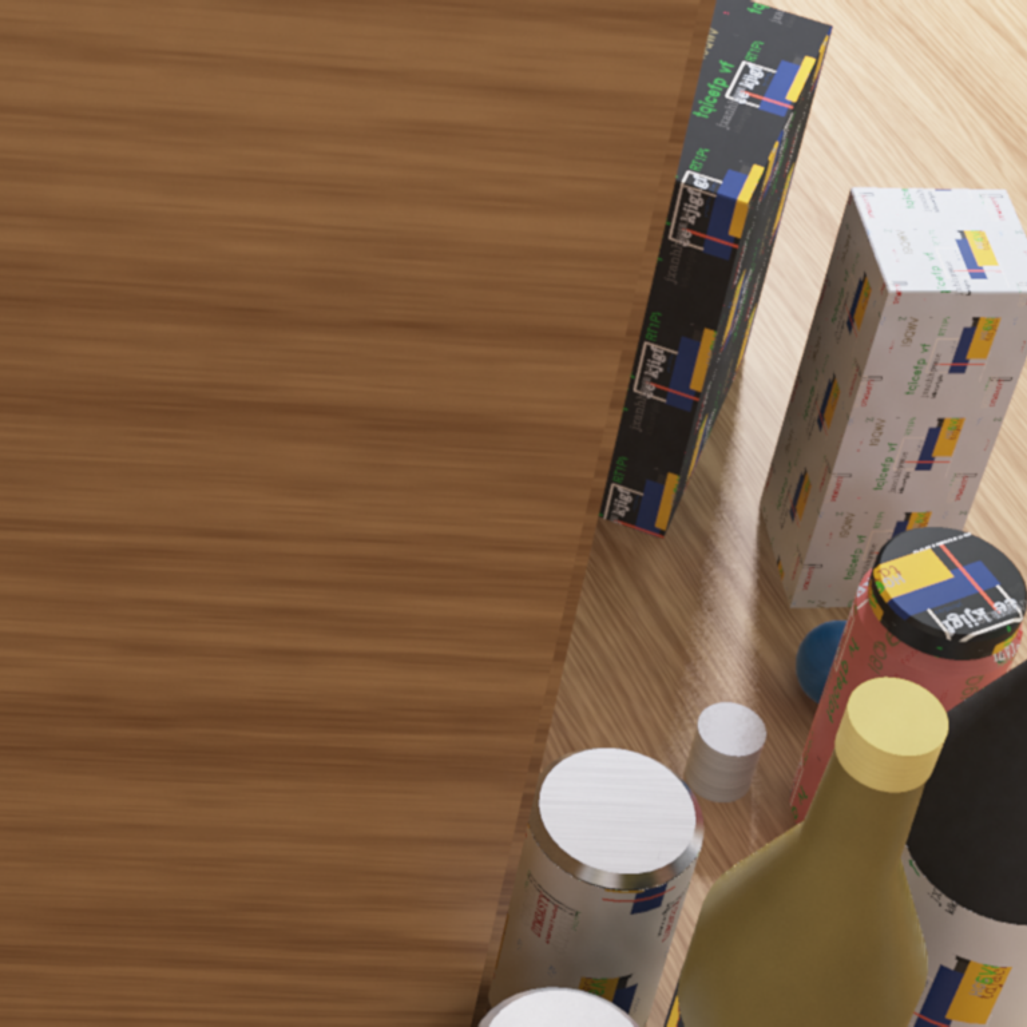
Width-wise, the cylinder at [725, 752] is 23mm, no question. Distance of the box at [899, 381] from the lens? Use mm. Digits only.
896

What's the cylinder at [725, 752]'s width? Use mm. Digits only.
23

